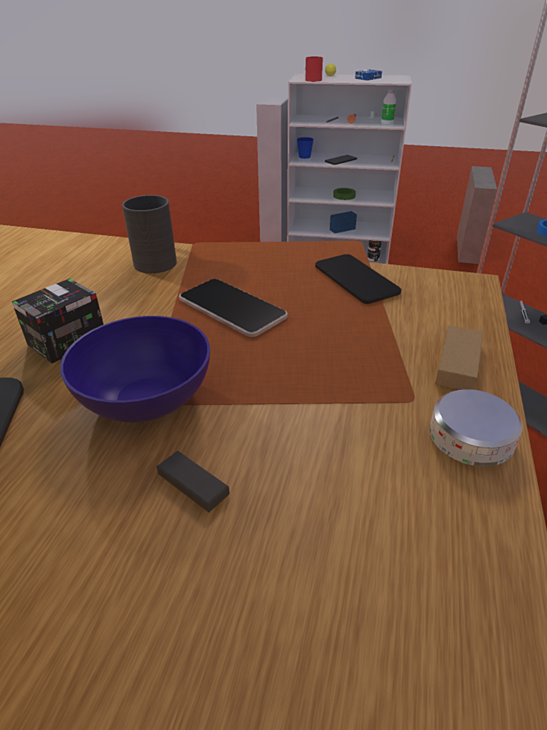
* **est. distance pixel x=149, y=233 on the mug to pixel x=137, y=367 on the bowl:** 27.9cm
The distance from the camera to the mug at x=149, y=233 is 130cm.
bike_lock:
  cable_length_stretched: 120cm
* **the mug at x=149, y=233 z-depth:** 130cm
